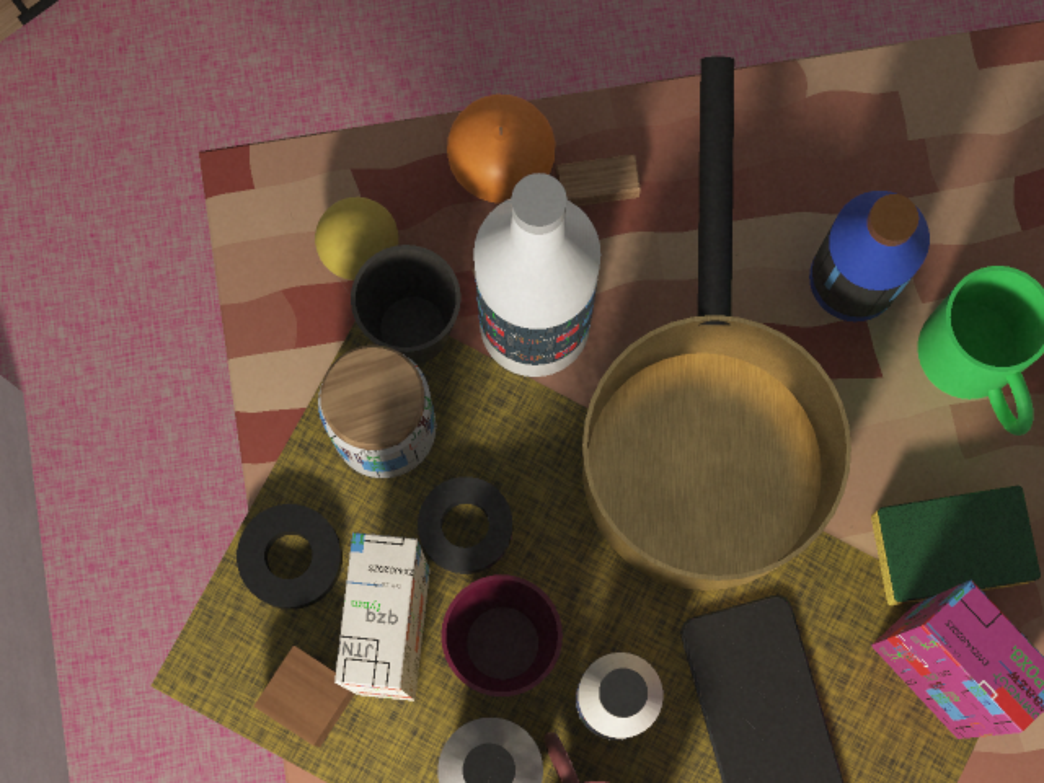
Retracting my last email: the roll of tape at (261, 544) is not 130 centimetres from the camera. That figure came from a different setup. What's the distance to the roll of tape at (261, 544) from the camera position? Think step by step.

Actual span ≈ 6.8 cm
Edges: (252, 593), (325, 520)
Span in pixels = √((325 - 252)² + (593 - 520)²) = 103 px
Focal length ≈ 2040 px
Depth = focal length · actual span / span in pixels = 2040 · 6.8 / 103 = 134.7 cm
